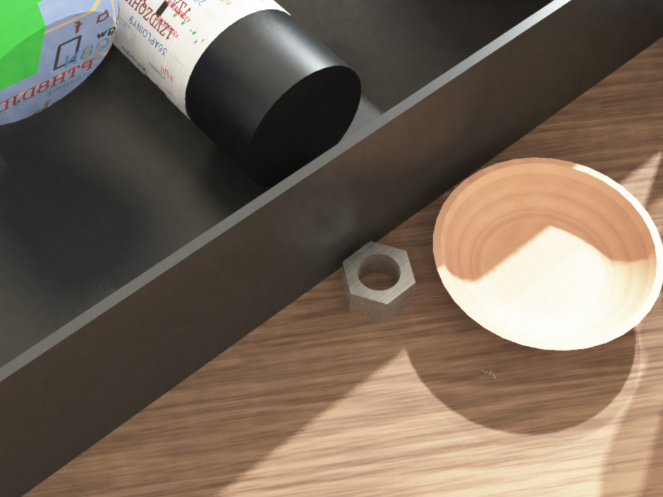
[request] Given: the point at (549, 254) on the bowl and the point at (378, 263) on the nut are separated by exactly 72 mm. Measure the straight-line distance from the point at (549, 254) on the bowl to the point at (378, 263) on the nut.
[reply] 72 mm.
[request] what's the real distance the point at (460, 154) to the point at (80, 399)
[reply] 188 mm.
